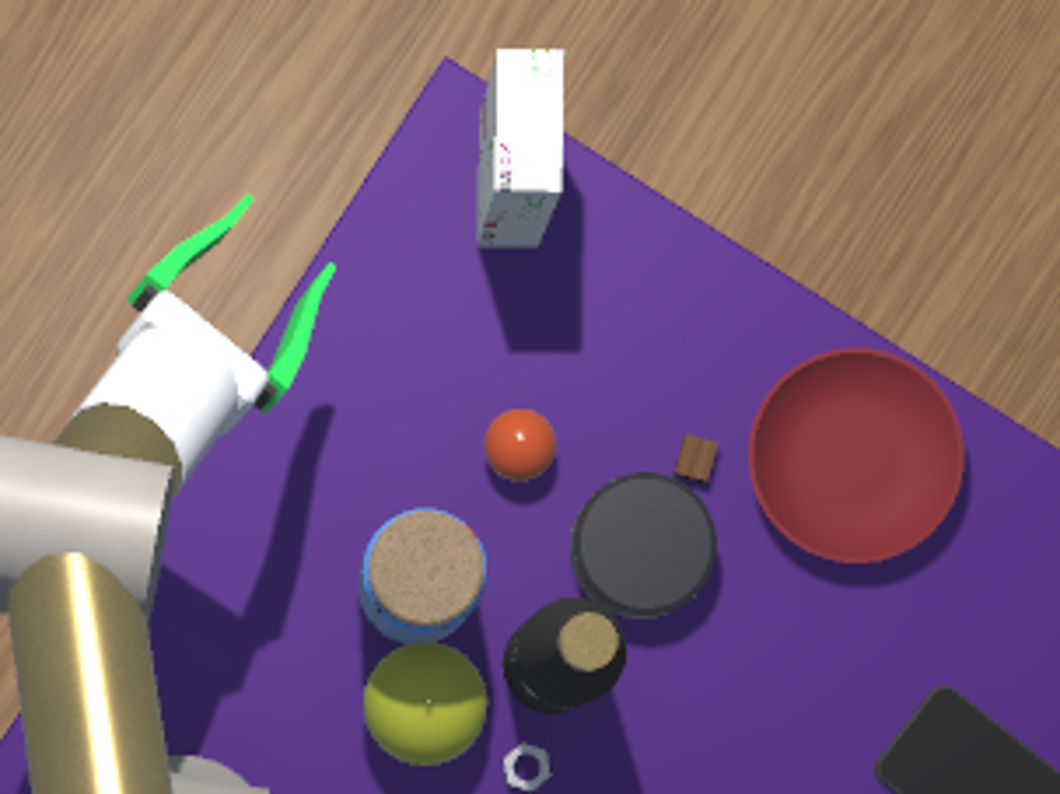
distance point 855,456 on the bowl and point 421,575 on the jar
Approx. 0.31 metres.

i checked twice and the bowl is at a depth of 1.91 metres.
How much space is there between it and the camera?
1.91 metres.

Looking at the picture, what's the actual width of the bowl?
Approx. 0.13 metres.

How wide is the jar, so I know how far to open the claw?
Approx. 0.07 metres.

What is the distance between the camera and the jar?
Approx. 1.78 metres.

